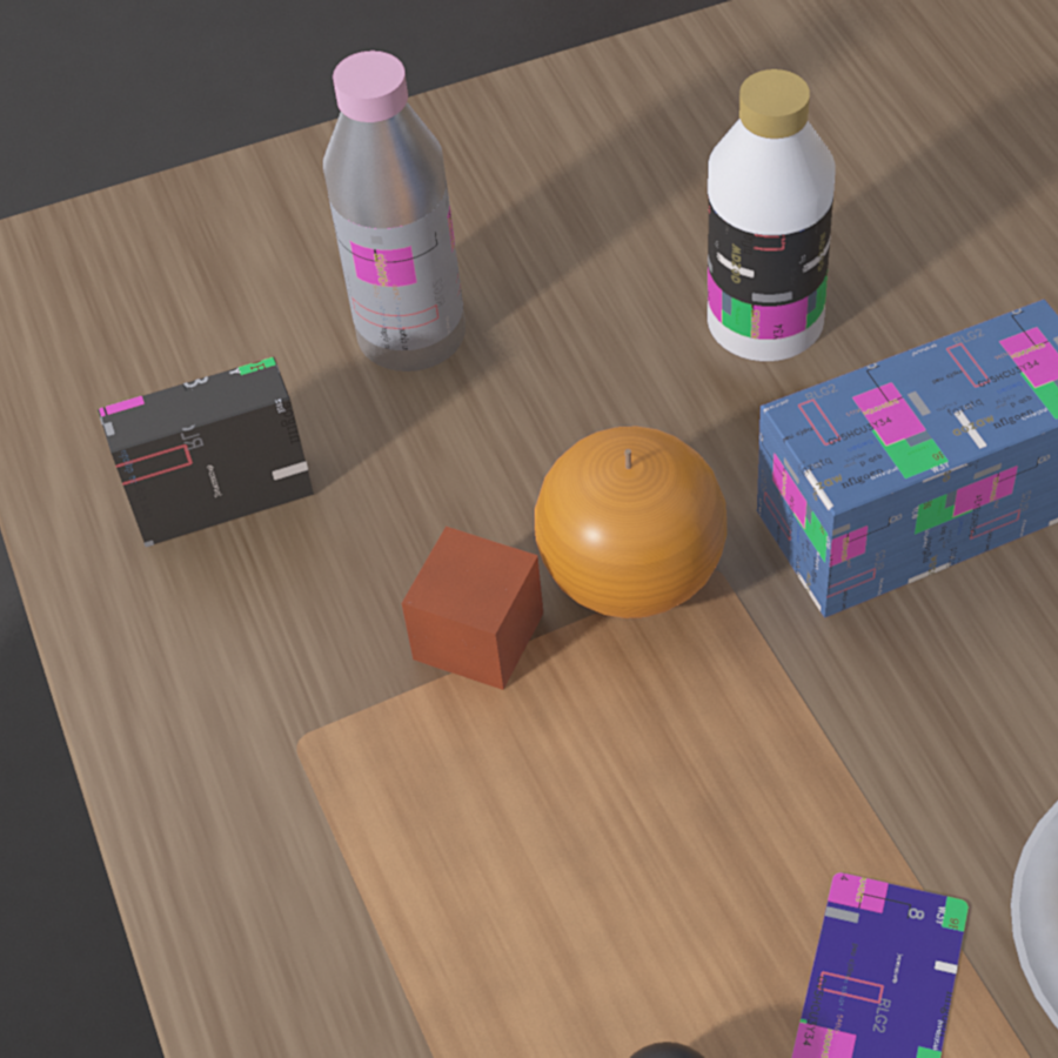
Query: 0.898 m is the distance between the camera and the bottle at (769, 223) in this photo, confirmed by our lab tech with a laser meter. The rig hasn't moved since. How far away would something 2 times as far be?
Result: 1.796 m
